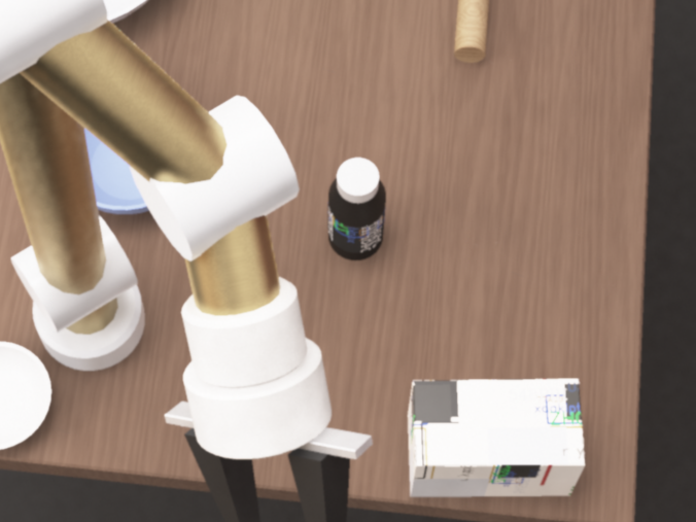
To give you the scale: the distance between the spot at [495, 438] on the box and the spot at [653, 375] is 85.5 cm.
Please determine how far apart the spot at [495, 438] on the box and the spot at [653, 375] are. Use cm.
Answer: Straight line: 85.5 centimetres.
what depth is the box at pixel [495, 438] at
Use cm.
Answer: 116.2 centimetres.
